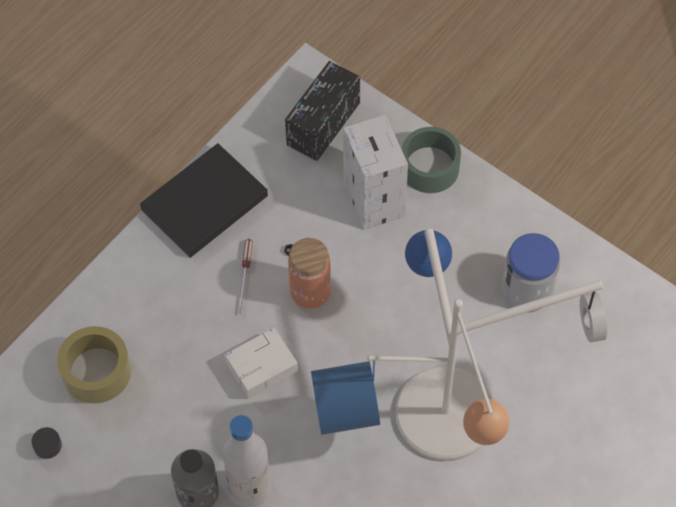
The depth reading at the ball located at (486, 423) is 7ft.
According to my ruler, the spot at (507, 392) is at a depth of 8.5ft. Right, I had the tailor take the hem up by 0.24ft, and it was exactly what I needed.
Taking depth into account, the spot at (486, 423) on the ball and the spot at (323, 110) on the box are 2.5ft apart.
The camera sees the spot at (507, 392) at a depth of 8.5ft.
